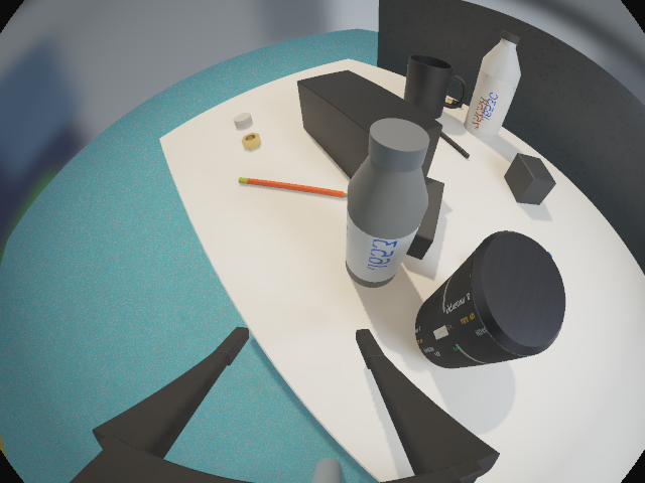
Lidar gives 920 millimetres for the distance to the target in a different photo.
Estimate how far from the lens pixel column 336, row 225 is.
Close to 251 millimetres.

